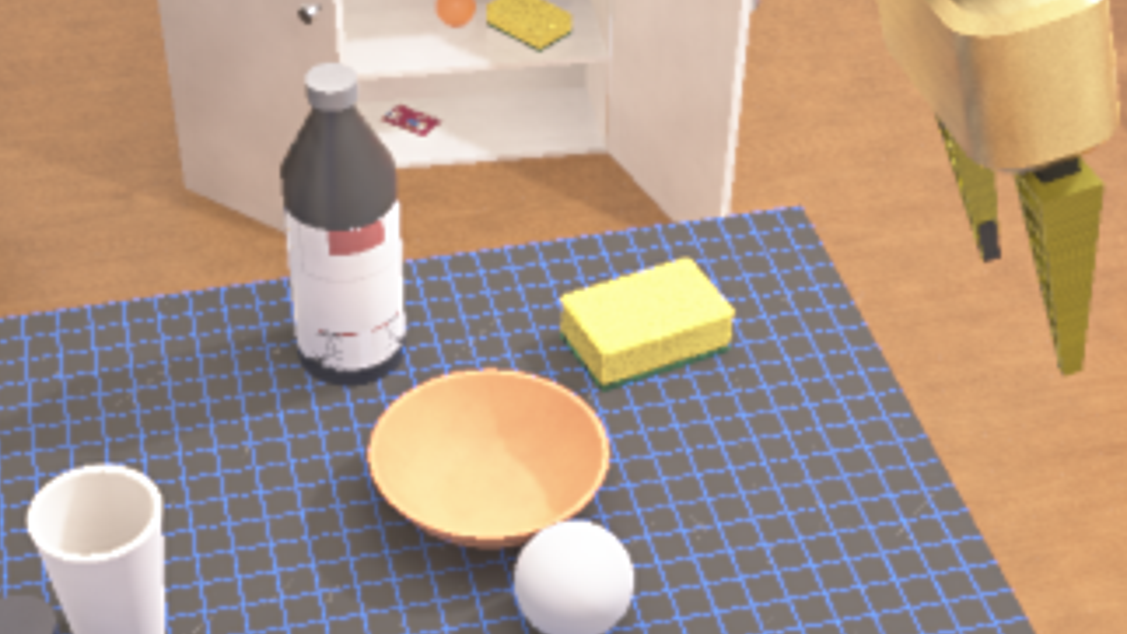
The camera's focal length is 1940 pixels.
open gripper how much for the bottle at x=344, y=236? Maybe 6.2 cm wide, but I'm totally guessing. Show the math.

Distance ≈ 116.8 cm
Endpoints: (289, 229), (397, 218)
Span in pixels = √((397 − 289)² + (229 − 218)²) = 109 px
True span = distance × span in pixels / focal length = 116.8 × 109 / 1940 = 6.6 cm
